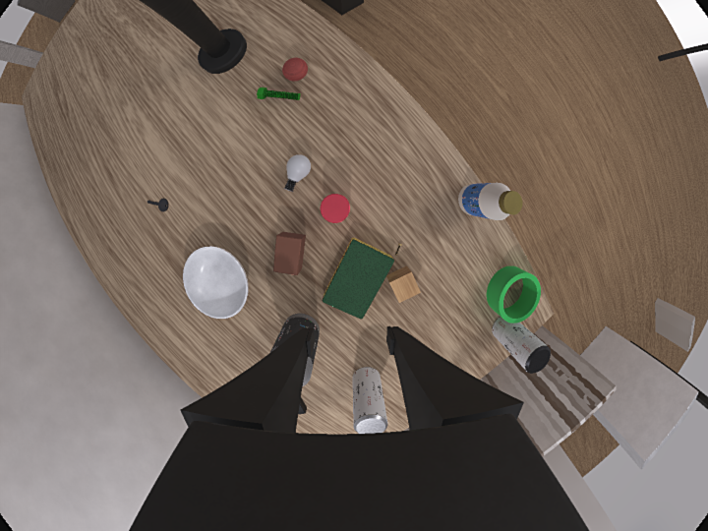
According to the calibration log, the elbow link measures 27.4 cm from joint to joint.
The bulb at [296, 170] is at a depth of 36 cm.
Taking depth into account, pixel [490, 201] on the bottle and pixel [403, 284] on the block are 17.7 cm apart.
